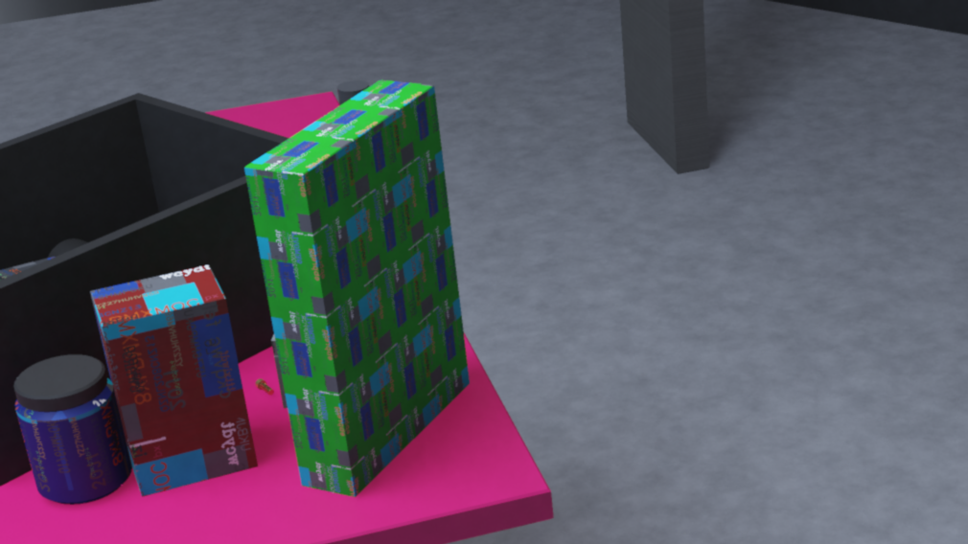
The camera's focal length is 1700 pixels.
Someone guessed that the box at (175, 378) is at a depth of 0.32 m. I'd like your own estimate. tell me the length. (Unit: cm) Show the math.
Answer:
Depth ≈ 141.4 cm
Opposite edges: (153, 277), (201, 481)
Apparent size = √((201 - 153)² + (481 - 277)²) = 210 px
Physical size = depth · apparent size / focal length = 141.4 · 210 / 1700 = 17.5 cm
